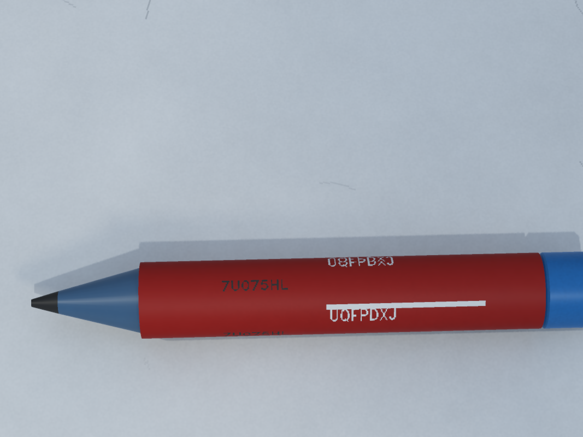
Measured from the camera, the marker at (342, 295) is 36.2 centimeters away.
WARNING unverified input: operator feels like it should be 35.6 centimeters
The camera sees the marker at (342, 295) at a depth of 36.2 centimeters.
